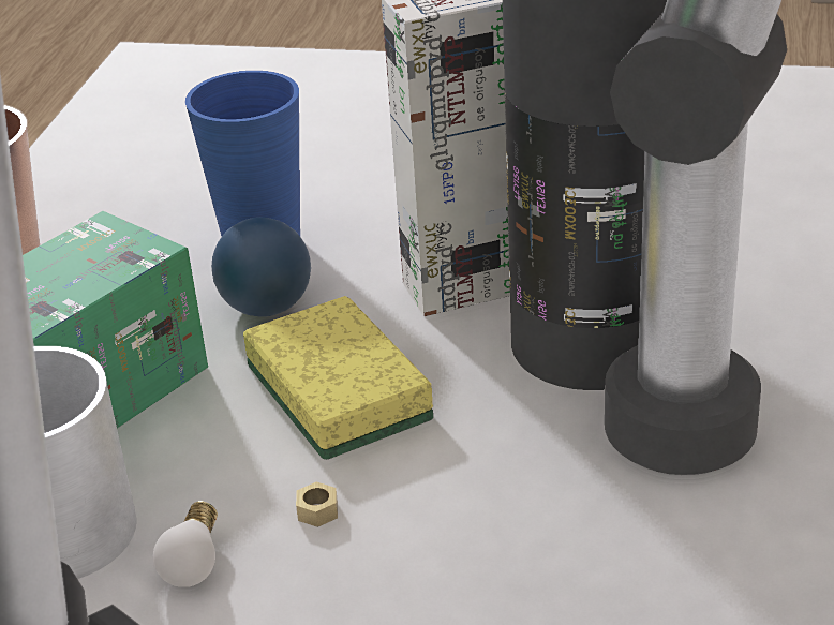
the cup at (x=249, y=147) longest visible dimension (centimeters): 9
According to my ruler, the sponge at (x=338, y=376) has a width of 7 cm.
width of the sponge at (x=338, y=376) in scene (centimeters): 7
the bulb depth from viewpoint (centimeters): 70
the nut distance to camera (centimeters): 73.9
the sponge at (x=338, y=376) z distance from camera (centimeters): 80.1
